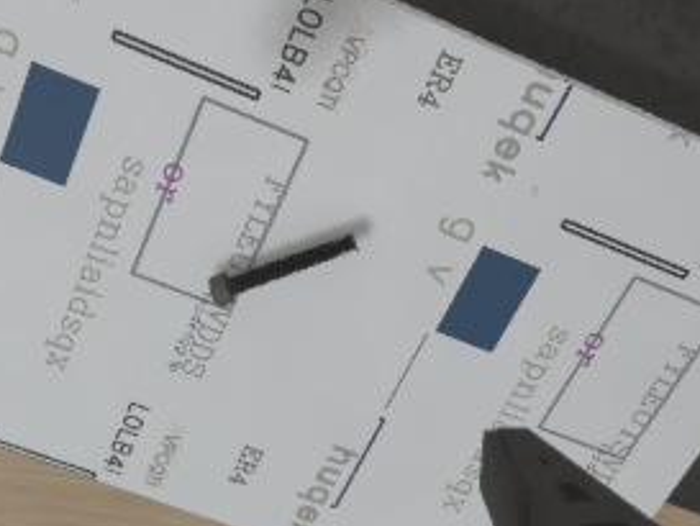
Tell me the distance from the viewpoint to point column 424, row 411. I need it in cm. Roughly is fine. The depth is 21cm.
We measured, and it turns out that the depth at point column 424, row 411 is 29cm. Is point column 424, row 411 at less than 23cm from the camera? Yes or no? No
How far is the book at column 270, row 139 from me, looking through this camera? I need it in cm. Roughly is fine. Depth: 24cm.
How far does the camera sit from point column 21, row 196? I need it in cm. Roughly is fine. 24cm from the camera.
